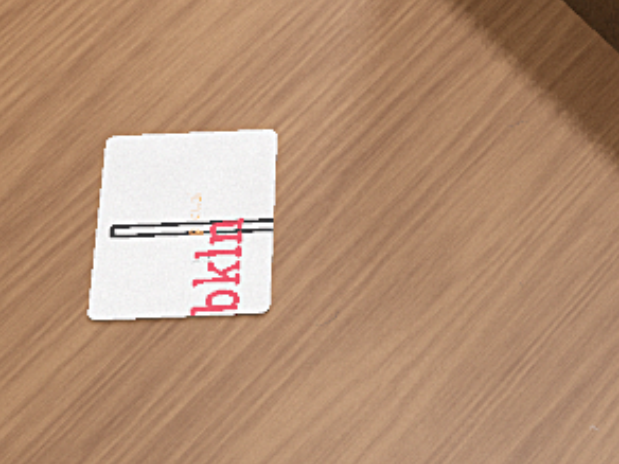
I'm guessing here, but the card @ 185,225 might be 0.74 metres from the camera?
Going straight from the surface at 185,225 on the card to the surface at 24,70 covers 0.1 metres.
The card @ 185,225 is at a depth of 0.98 metres.
